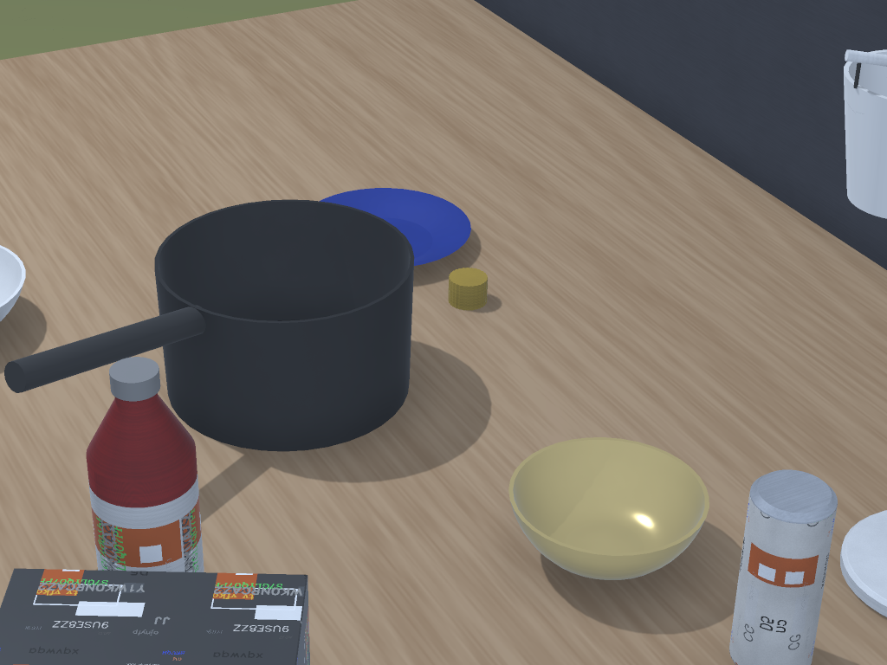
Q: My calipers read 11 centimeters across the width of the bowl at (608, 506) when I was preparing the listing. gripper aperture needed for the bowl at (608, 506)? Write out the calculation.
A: Real size ≈ 11.0 cm (your figure)
There's nothing to calculate: the width is 11.0 cm.
